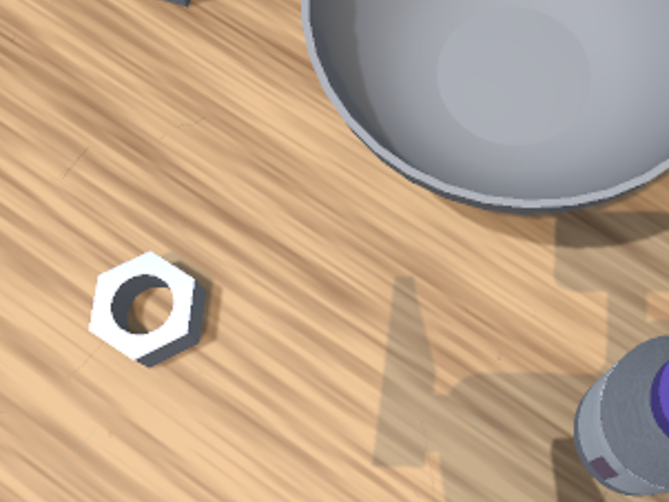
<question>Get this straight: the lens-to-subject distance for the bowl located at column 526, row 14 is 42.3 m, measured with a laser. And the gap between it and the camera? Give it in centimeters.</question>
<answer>42.3 m can't be right. It looks like about 42.3 centimetres.</answer>
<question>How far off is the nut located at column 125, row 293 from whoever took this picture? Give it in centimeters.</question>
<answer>Approximately 39.6 centimetres.</answer>
